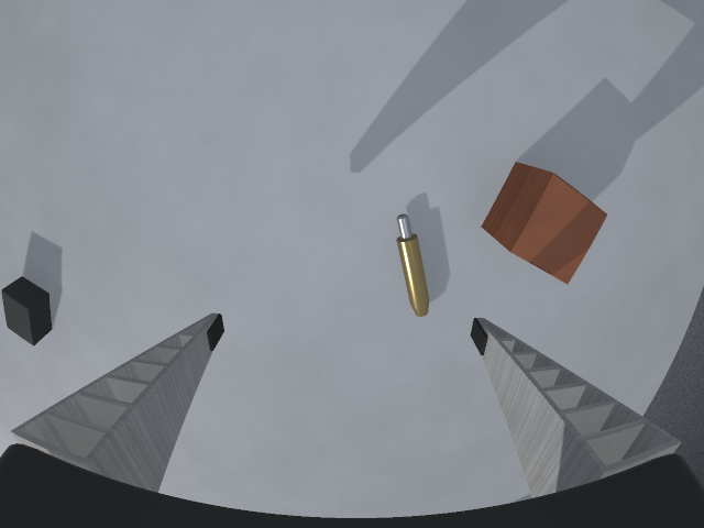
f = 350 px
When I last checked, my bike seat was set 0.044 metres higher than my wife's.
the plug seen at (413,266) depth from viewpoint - 0.159 metres
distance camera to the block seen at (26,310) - 0.155 metres
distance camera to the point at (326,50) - 0.131 metres
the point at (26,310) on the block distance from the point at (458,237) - 0.267 metres
